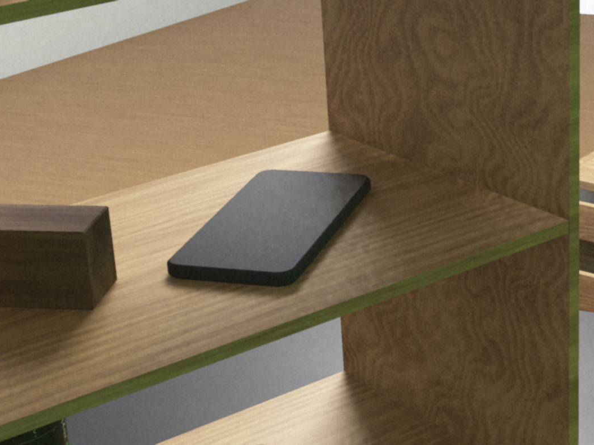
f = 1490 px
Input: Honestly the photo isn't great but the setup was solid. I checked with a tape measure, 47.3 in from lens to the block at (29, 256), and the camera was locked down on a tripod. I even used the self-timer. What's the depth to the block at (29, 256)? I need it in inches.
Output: 47.3 in.
